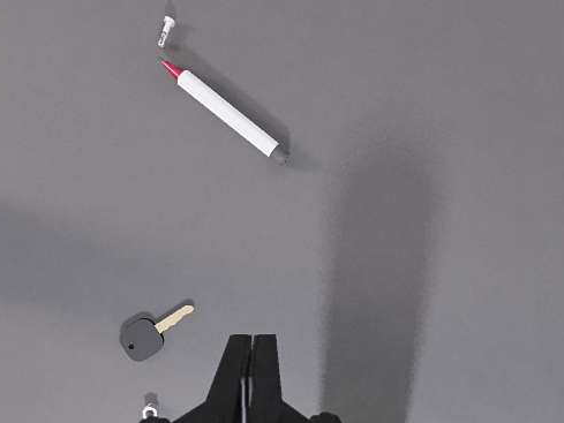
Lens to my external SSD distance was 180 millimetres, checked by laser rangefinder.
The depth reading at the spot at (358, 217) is 236 millimetres.
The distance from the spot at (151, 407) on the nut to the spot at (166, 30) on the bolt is 276 millimetres.
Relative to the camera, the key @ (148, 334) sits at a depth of 229 millimetres.
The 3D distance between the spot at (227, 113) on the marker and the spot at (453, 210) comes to 187 millimetres.
